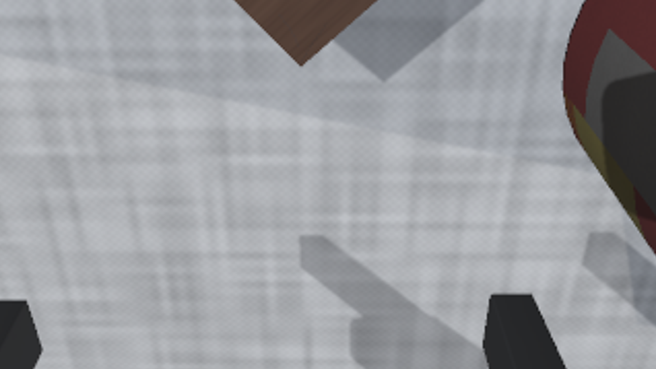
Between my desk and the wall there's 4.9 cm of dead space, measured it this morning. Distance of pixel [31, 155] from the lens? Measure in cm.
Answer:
16.2 cm.
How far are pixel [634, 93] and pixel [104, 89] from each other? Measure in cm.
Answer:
Roughly 11.1 cm.
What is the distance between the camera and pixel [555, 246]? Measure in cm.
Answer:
Estimated at 17.7 cm.
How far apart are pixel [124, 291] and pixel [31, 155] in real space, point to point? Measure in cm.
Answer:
About 4.6 cm.
